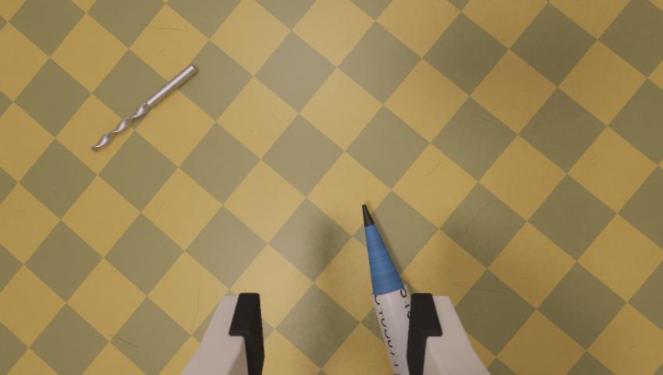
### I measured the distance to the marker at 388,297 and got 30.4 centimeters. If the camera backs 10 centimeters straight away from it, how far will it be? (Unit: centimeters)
40.4

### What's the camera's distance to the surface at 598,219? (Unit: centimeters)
32.1

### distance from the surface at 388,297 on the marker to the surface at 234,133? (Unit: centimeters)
14.8

